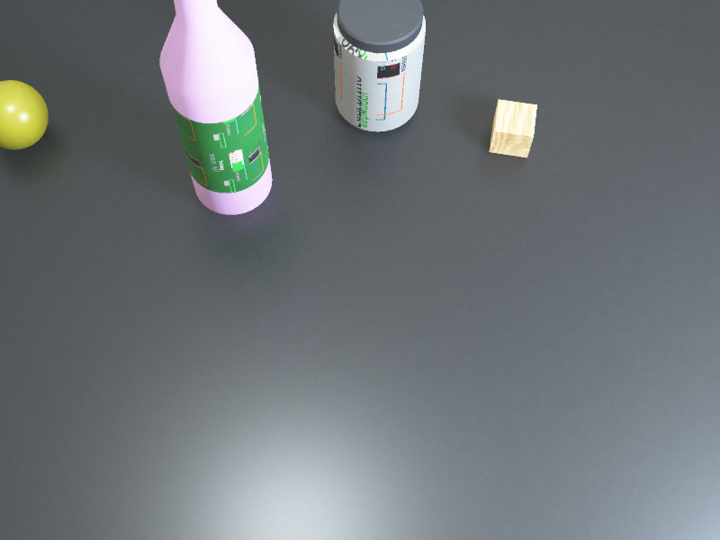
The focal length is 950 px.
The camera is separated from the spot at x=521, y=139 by 913 mm.
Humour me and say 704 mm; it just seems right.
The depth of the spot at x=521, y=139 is 913 mm.
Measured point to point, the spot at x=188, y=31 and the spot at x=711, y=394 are 538 mm apart.
